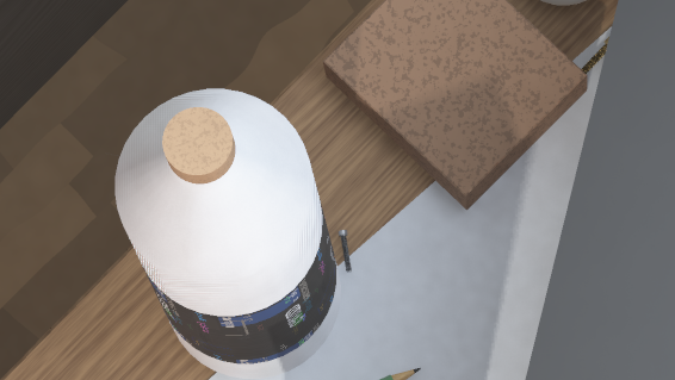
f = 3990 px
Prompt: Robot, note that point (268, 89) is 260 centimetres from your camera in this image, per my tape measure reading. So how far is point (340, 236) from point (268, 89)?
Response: 72 centimetres.

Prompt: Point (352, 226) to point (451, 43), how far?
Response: 10 centimetres.

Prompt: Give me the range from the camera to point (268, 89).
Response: 260 centimetres.

